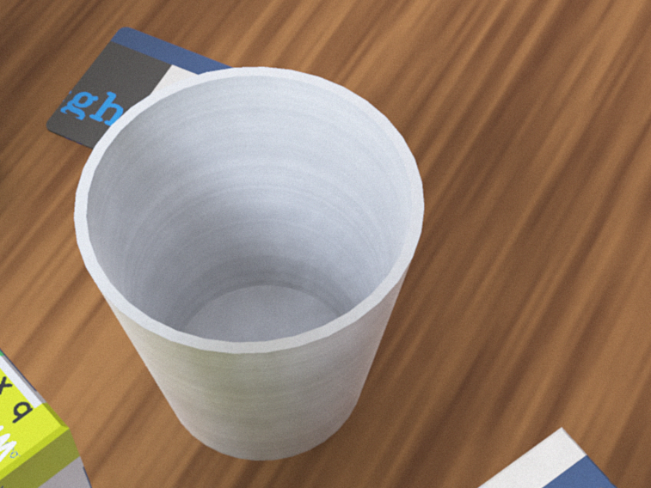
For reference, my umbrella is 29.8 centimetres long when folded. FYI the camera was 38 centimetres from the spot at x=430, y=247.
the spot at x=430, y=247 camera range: 38 centimetres
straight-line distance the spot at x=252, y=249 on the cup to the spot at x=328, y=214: 2.9 centimetres
